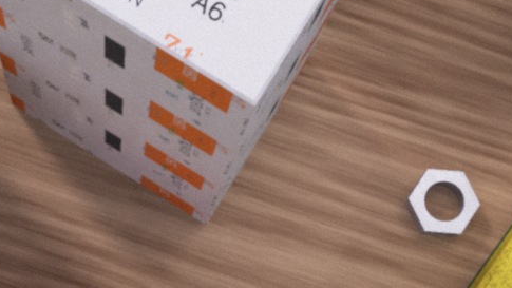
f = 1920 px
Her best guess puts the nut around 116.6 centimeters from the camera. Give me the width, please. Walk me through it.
Distance from the camera ~ 59.5 cm
Edges: (416, 186), (468, 220)
Size in the image = sqrt((468 - 416)**2 + (220 - 186)**2) = 62 px
Physical size = distance from the camera * size in the image / focal length = 59.5 * 62 / 1920 = 1.9 cm
